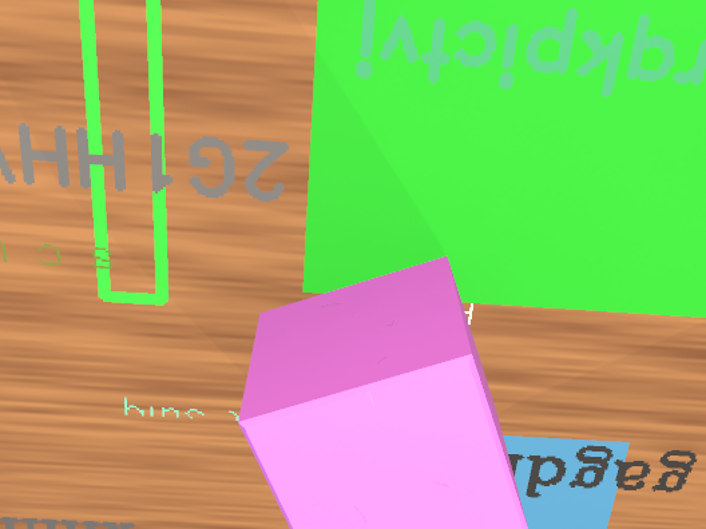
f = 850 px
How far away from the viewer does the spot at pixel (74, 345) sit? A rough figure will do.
18 centimetres.
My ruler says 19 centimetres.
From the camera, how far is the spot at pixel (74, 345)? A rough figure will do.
19 centimetres.
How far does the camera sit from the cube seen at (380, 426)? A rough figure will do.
15 centimetres.
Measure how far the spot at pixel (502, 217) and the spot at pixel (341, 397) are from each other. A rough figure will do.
6 centimetres.
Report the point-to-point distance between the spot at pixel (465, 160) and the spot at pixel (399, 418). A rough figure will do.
6 centimetres.
